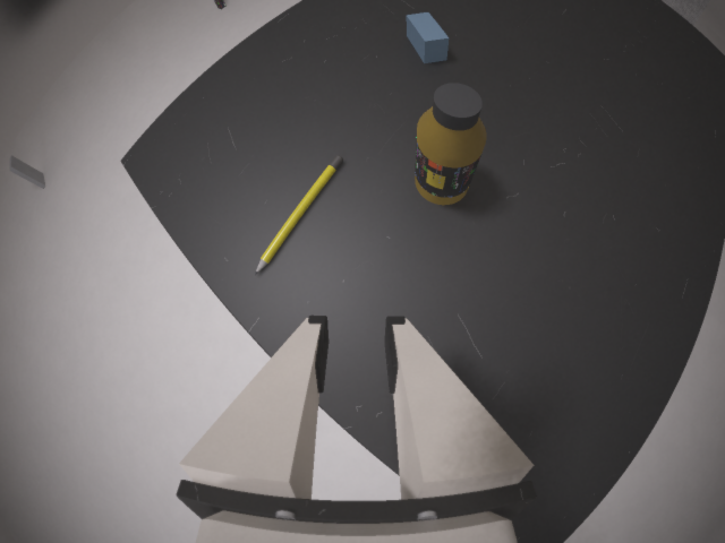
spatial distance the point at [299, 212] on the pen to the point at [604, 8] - 25.6 in
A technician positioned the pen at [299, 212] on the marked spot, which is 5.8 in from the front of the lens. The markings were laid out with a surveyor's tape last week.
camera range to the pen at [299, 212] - 5.8 in
